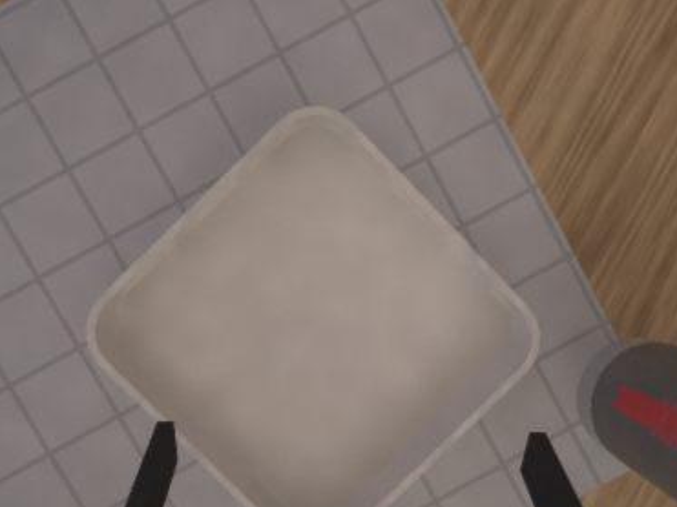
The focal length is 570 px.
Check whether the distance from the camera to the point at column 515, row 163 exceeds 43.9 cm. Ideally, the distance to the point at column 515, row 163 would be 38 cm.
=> nope
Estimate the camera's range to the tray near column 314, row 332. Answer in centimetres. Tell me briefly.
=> About 29.5 cm.
